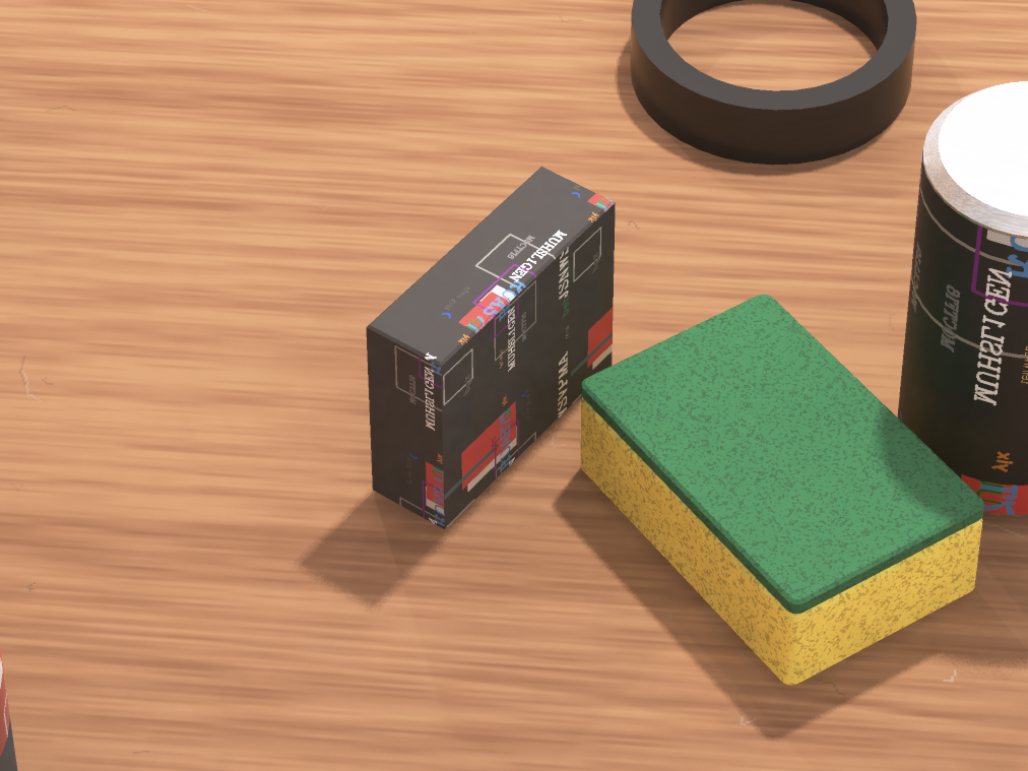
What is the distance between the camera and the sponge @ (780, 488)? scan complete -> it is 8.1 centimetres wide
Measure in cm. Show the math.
Physical span = 8.1 cm (your figure)
Opposite edges: (682, 575), (873, 395)
Apparent span = √((873 − 682)² + (575 − 395)²) = 262 px
Focal length ≈ 3890 px
Distance = focal length × physical span / apparent span = 3890 × 8.1 / 262 = 120.3 cm
